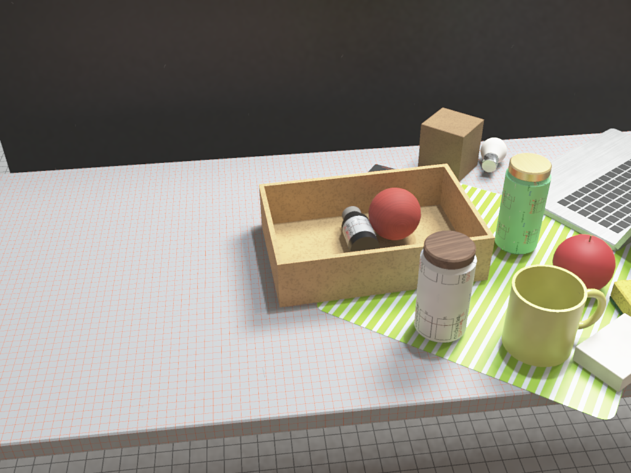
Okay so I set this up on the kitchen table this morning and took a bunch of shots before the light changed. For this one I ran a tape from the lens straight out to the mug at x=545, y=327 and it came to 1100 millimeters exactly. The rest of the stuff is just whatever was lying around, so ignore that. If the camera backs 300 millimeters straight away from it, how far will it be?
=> 1400 millimeters
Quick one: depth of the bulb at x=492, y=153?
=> about 1602 millimeters
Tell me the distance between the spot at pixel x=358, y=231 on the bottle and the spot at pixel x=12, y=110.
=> about 996 millimeters
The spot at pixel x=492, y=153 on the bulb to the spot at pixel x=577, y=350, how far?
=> about 585 millimeters
